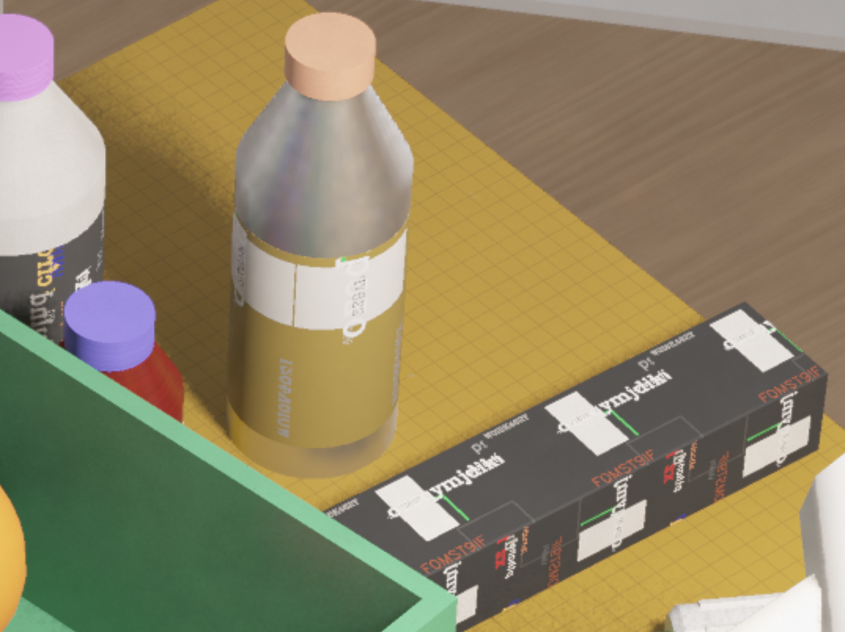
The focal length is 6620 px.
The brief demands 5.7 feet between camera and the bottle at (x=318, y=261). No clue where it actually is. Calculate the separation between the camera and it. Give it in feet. 7.3 feet
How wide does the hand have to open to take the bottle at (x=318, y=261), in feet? 0.2 feet
